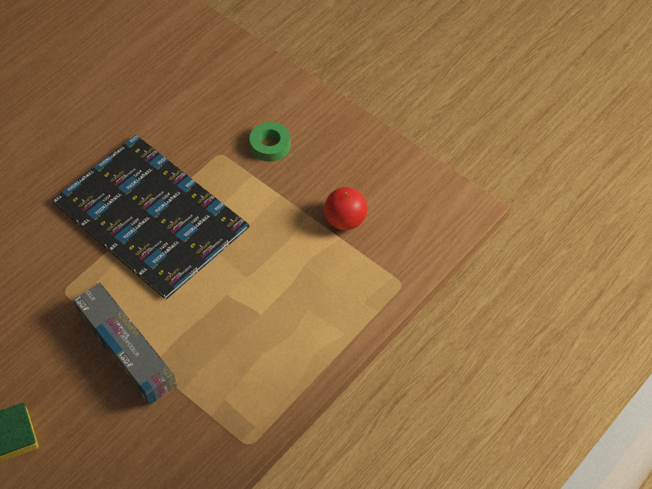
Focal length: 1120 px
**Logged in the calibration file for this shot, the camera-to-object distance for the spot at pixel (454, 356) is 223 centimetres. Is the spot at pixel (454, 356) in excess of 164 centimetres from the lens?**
Yes.

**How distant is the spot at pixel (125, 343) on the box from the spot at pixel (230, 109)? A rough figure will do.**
41 centimetres.

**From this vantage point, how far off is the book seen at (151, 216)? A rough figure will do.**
147 centimetres.

